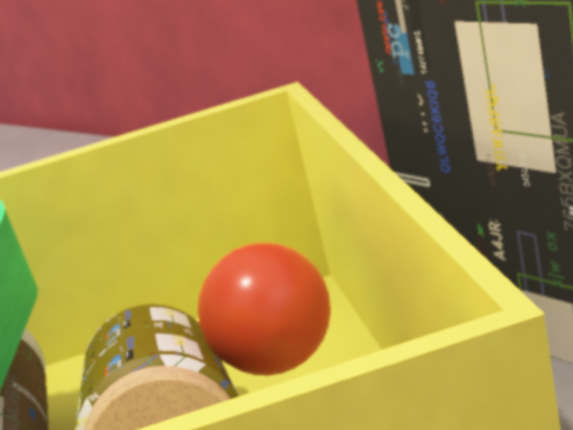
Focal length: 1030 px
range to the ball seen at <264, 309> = 0.41 m
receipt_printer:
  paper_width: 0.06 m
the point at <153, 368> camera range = 0.38 m
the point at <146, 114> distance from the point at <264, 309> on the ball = 0.56 m
